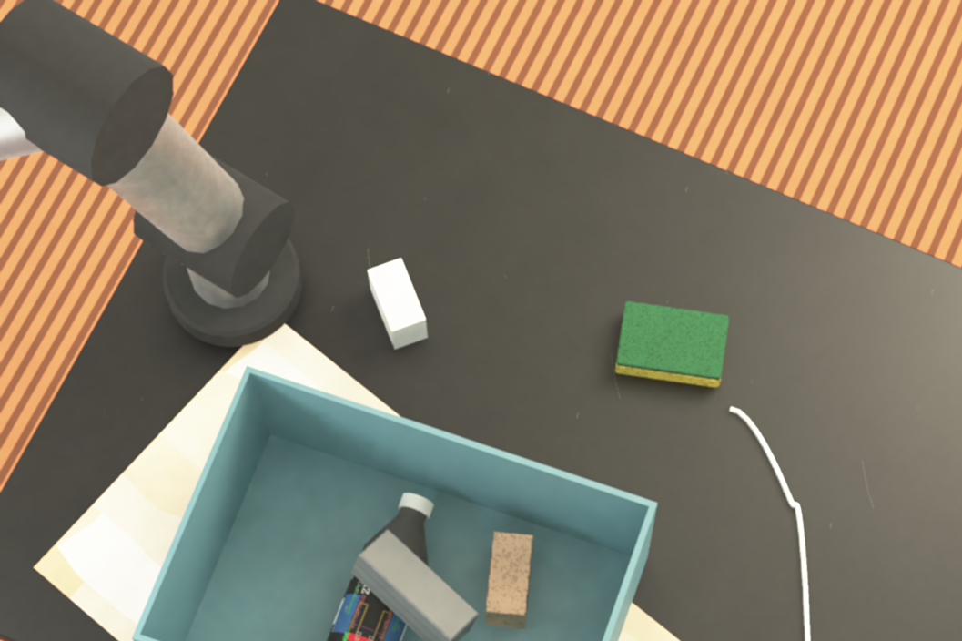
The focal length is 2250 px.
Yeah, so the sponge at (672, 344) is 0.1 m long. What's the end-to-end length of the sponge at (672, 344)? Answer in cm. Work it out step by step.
Physical size ≈ 10.0 cm, as given
No estimate is needed, so the answer is 10.0 cm.
